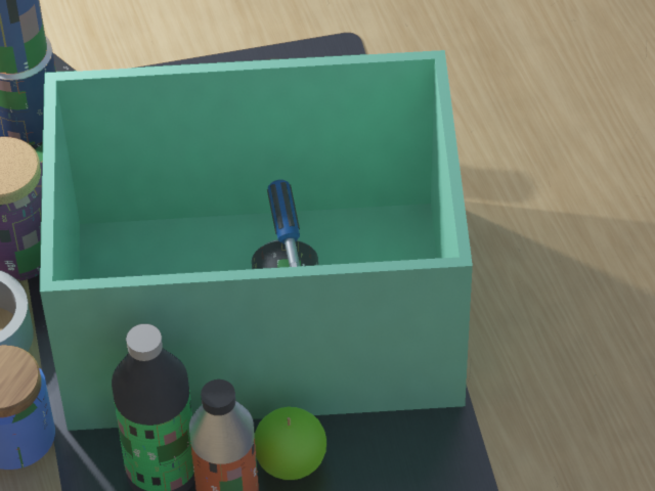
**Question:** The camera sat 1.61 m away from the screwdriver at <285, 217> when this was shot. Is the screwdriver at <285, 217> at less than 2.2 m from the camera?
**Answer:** Yes

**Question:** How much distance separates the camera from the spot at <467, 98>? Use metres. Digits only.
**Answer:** 1.78

